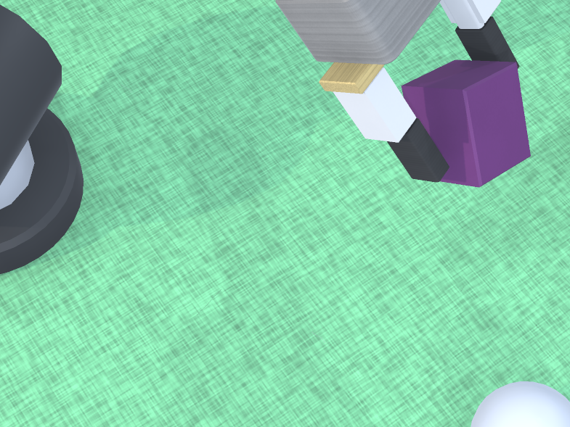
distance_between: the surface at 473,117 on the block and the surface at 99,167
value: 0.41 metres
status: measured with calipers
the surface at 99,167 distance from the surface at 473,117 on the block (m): 0.41
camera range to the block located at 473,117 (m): 0.48
